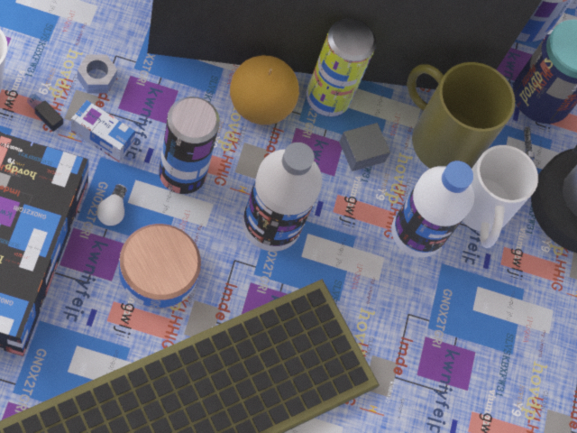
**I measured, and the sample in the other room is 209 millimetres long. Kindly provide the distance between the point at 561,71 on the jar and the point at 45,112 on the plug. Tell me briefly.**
It comes to 575 millimetres.

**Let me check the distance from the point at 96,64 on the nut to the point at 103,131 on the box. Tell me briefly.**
approx 99 millimetres

